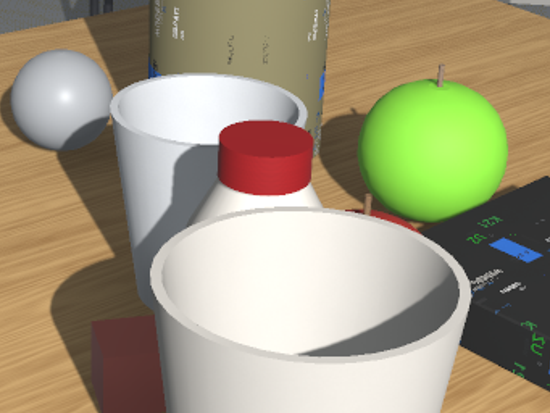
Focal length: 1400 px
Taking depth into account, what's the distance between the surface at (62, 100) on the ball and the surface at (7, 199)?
Approximately 5.5 centimetres
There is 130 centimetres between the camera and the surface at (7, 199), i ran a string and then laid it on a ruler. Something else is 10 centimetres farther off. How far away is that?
140 centimetres
